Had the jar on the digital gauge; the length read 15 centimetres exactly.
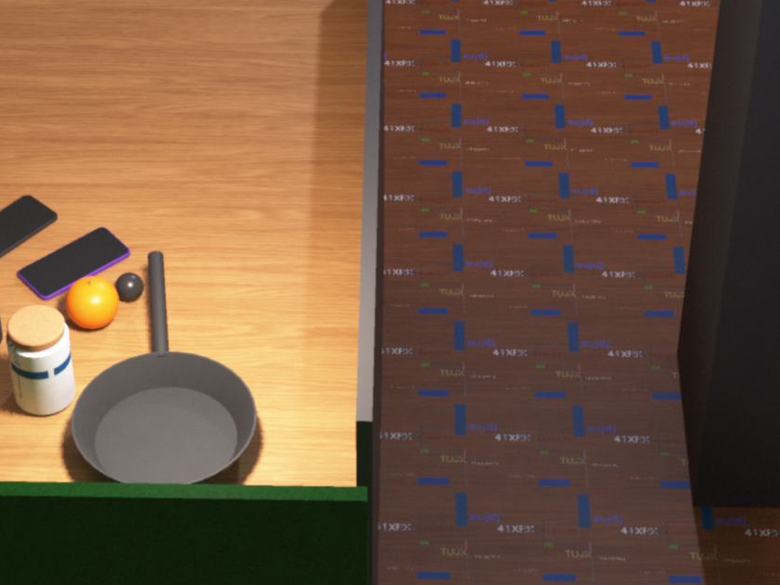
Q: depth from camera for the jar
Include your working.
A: Actual size ≈ 15.0 cm, as given
Edges: (33, 305), (46, 413)
Size in the image = √((46 − 33)² + (413 − 305)²) = 109 px
Focal length ≈ 2410 px
Depth = focal length × actual size ÷ size in the image = 2410 × 15.0 ÷ 109 = 331.7 cm
